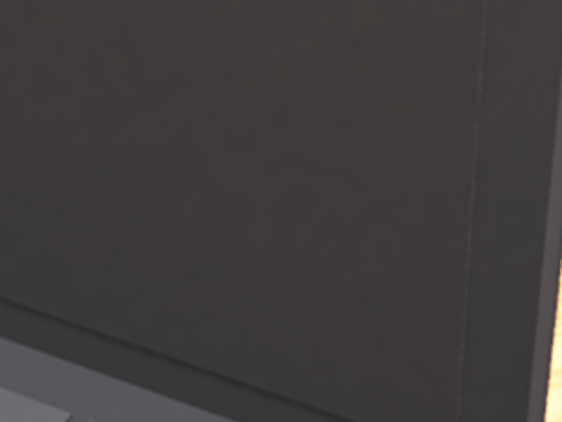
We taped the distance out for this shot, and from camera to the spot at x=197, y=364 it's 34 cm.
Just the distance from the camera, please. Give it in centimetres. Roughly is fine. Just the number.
34
